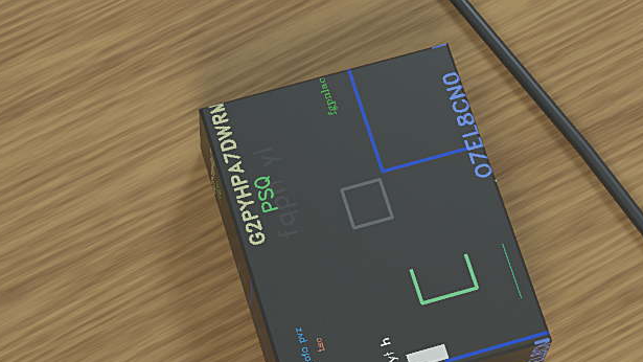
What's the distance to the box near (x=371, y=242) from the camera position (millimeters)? around 546 mm
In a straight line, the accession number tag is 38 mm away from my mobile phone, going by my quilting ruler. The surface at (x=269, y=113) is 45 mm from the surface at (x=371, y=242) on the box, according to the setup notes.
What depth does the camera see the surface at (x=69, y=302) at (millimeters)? around 613 mm
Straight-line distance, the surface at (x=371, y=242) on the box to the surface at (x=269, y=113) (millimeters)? 45 mm
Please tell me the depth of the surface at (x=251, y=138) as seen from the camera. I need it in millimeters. around 599 mm
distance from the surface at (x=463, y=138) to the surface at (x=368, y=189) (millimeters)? around 29 mm
